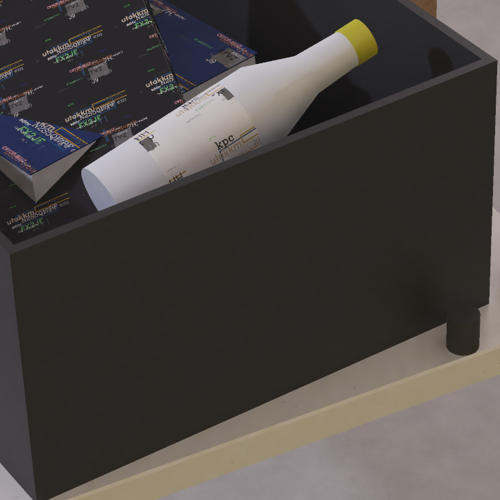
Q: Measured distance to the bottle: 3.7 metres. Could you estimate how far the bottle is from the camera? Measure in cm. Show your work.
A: Distance from the camera = 370.0 cm (given)
There's nothing to calculate: the depth is 370.0 cm.
